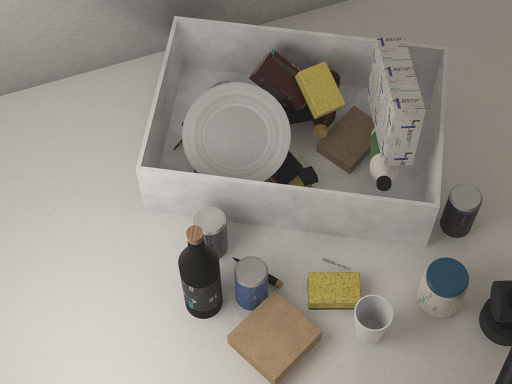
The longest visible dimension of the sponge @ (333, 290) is 0.1 m.
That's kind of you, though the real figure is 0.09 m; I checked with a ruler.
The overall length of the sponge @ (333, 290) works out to 0.09 m.
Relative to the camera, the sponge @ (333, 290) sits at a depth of 1.56 m.
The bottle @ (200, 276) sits 1.42 m from the camera.
